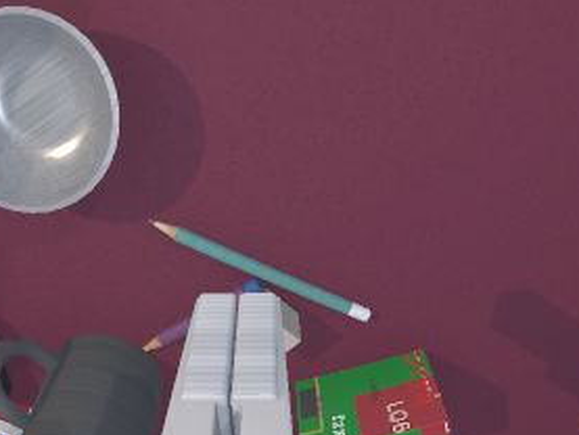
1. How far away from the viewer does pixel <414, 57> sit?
23.8 centimetres.
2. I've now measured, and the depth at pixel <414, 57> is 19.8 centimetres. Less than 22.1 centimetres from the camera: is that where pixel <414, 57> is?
Yes.
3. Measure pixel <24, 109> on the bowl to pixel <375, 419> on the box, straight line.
20.1 centimetres.
